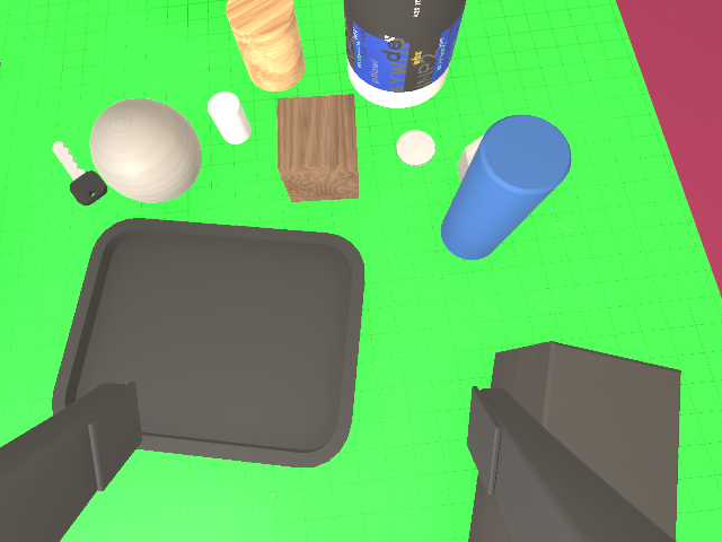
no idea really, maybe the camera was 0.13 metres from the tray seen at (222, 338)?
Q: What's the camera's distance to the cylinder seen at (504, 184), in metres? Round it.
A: 0.15
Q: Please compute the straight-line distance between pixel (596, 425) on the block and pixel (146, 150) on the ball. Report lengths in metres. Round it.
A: 0.23
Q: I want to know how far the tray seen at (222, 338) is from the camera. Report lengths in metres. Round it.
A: 0.22
